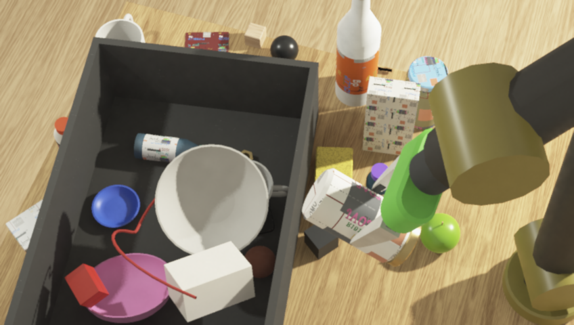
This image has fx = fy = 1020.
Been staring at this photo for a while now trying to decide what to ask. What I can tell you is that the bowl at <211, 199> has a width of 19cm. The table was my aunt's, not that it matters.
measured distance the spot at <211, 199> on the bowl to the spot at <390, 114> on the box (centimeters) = 35
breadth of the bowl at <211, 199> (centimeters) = 19
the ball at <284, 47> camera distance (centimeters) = 200
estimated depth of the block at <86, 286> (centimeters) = 168
